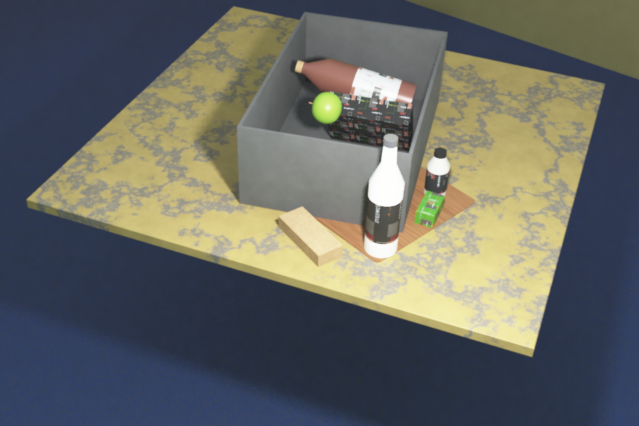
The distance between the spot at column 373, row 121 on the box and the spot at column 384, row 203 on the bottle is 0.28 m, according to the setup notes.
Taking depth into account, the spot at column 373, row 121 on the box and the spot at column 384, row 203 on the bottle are 0.28 m apart.
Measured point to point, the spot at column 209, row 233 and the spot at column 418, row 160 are 0.41 m apart.
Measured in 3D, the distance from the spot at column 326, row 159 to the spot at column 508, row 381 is 0.93 m.
